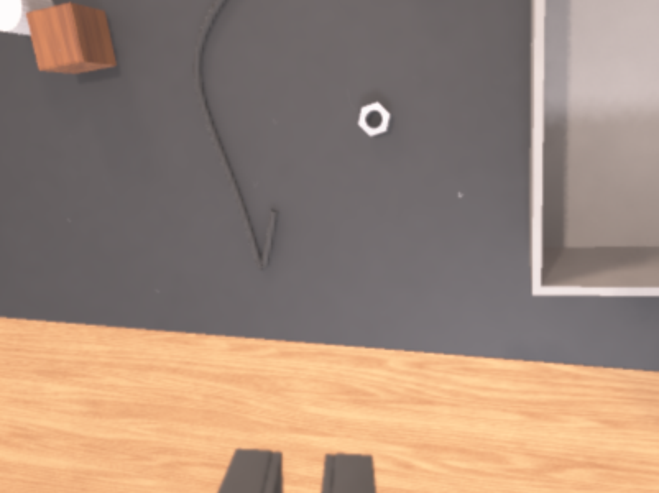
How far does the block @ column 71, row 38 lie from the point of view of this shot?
0.361 meters
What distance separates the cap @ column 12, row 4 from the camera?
0.373 meters
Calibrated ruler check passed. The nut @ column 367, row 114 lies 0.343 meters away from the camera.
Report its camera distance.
0.343 meters
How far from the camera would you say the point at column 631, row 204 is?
0.312 meters
